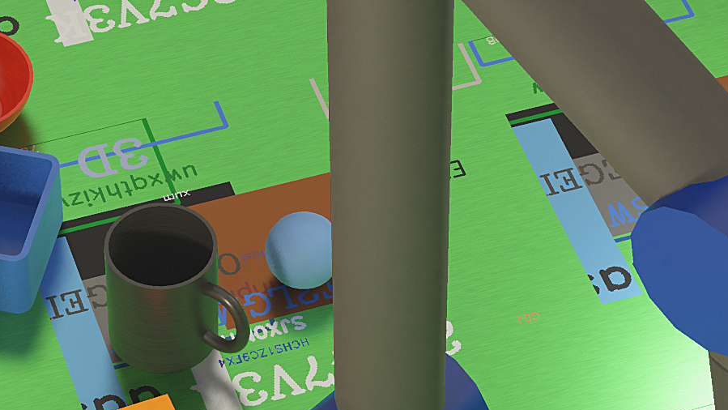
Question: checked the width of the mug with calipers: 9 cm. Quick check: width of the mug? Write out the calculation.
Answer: Real size ≈ 9.0 cm, as given
No estimate is needed, so the answer is 9.0 cm.
